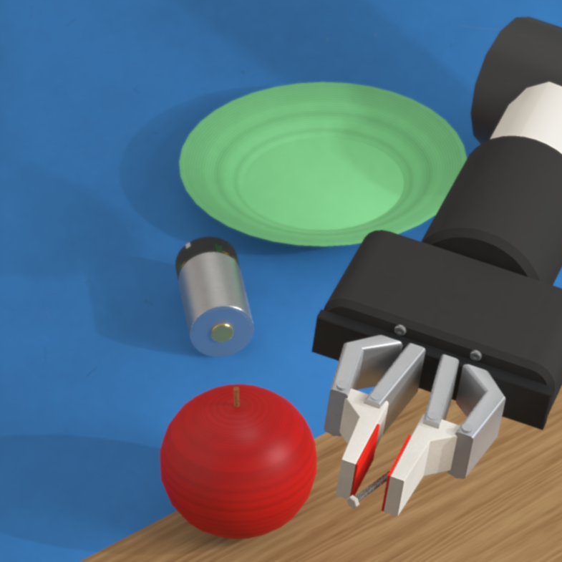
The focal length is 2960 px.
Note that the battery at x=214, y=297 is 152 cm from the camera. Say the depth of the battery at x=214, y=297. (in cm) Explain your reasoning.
Depth ~ 152.0 cm (your figure)
So the depth is 152.0 cm.
